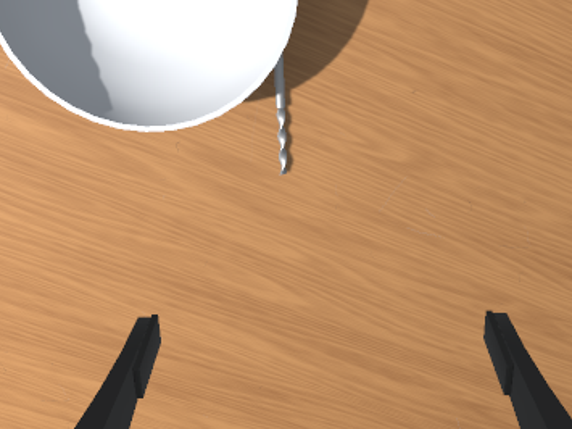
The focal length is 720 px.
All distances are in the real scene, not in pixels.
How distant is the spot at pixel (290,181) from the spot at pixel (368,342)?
Roughly 5 in.
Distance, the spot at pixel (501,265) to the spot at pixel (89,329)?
Roughly 10.3 in.
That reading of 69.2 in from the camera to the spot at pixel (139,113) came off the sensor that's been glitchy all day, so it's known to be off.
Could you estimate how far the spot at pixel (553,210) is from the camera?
Roughly 16.7 in.
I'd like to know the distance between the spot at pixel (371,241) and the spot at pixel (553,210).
Roughly 4.3 in.
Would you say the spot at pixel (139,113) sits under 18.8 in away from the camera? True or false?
True.
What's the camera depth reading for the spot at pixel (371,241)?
Roughly 17.2 in.
